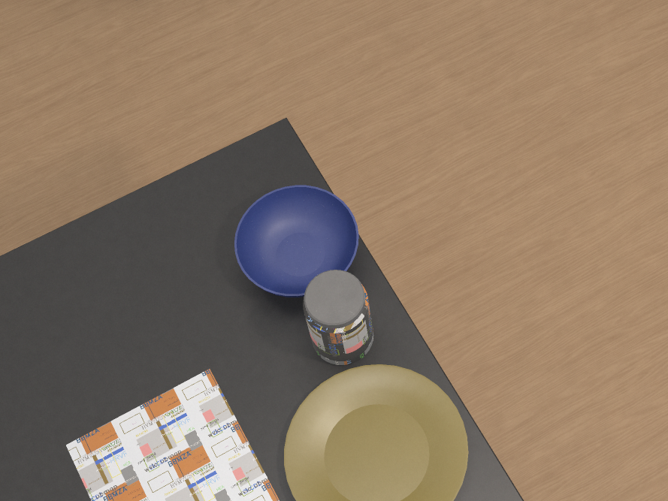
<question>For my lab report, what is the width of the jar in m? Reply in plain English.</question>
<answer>The jar: about 0.08 m.</answer>
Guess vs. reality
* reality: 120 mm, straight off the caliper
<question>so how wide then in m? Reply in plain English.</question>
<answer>0.12 m</answer>
